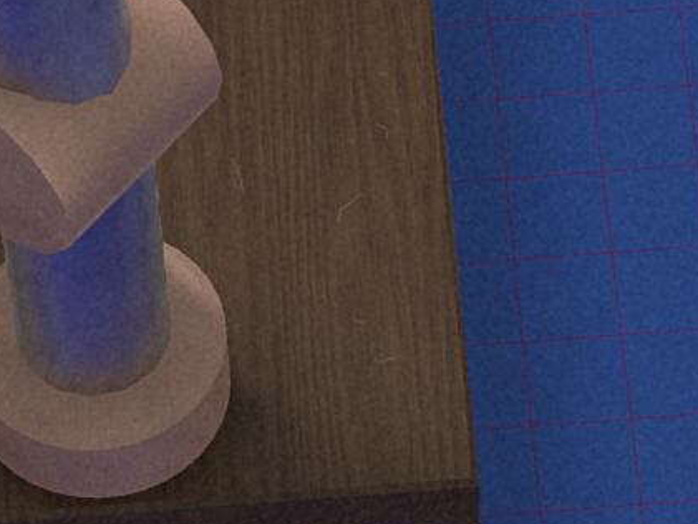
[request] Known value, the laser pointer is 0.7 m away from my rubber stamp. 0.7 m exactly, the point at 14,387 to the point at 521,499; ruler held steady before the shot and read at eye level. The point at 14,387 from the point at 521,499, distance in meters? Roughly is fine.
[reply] 0.7
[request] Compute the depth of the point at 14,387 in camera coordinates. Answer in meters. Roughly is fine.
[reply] 1.4
